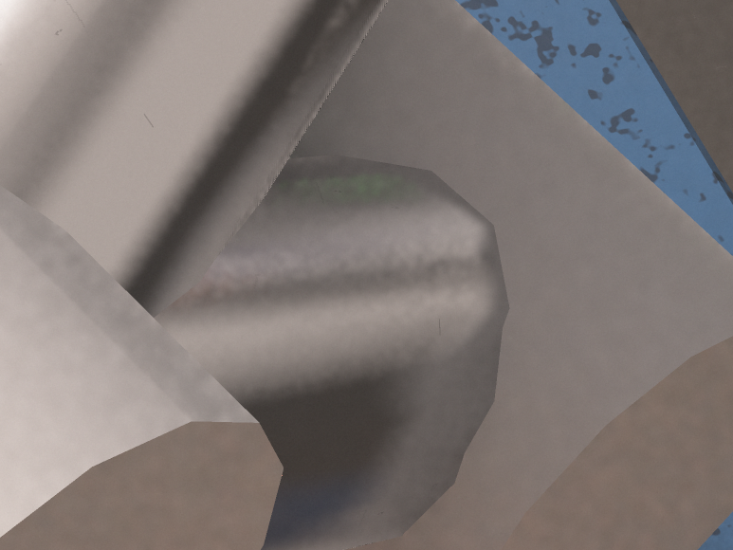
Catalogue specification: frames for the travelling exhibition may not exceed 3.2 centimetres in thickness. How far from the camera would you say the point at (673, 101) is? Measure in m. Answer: Roughly 0.925 meters.
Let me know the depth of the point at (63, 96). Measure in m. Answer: It's roughly 0.596 meters from the lens.
